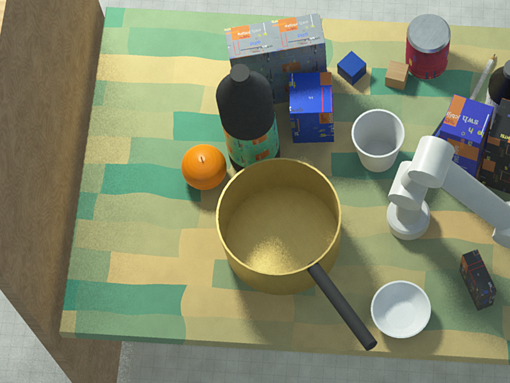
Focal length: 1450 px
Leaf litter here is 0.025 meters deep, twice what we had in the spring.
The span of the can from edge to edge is 0.07 meters.
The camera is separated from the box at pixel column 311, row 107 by 2.38 meters.
